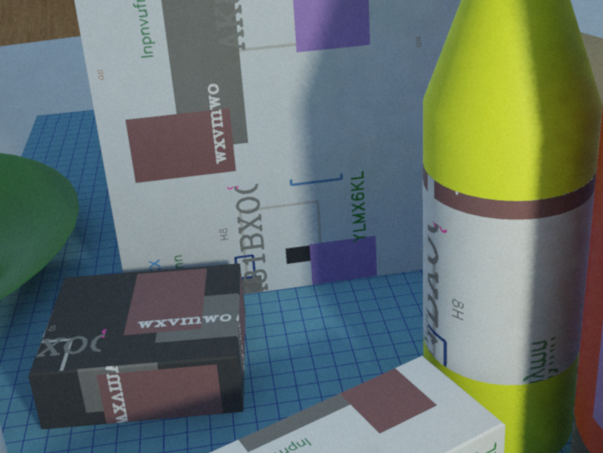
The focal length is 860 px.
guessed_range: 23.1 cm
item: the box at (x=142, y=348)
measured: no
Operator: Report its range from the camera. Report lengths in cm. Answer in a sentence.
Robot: Its depth is about 36.1 cm.
